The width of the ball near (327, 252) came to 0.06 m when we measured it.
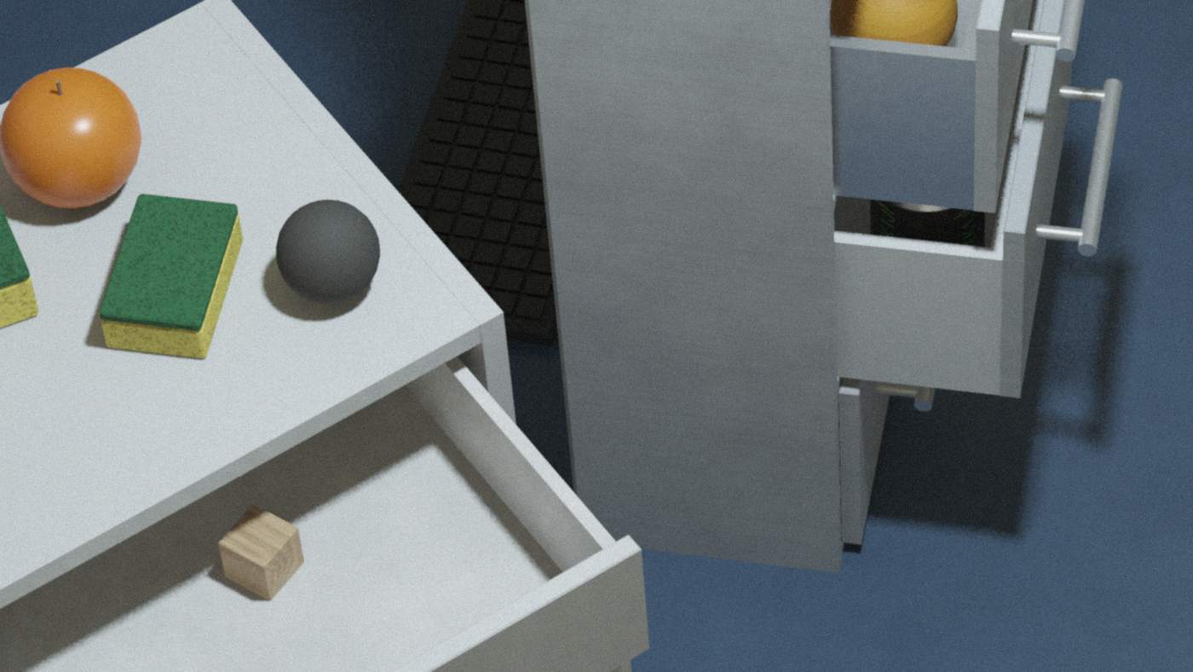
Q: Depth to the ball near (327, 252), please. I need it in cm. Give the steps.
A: True size ≈ 6.0 cm (given)
Edges: (275, 251), (379, 251)
Size in pixels = 379 - 275 = 104 px
Focal length ≈ 4450 px
Distance = focal length * true size / size in pixels = 4450 * 6.0 / 104 = 256.7 cm
